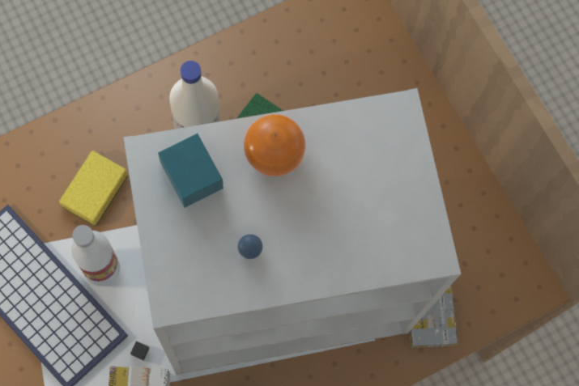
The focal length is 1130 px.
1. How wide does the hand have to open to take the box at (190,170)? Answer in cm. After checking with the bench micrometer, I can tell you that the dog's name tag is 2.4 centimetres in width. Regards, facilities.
Roughly 6 centimetres
